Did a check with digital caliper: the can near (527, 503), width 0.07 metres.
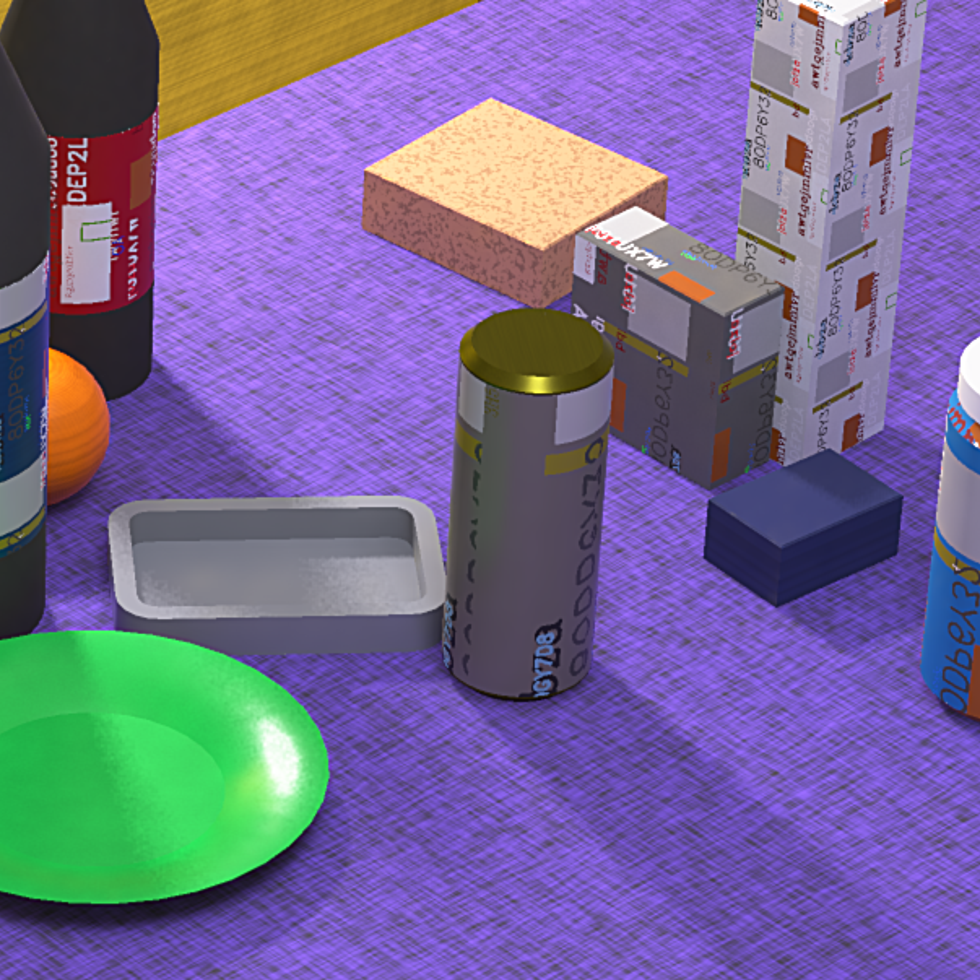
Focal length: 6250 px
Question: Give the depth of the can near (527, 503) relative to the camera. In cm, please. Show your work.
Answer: Real span = 7.0 cm (your figure)
Edges: (451, 499), (602, 510)
Span in the image = √((602 − 451)² + (510 − 499)²) = 151 px
Depth = focal length × real span / span in the image = 6250 × 7.0 / 151 = 289.7 cm
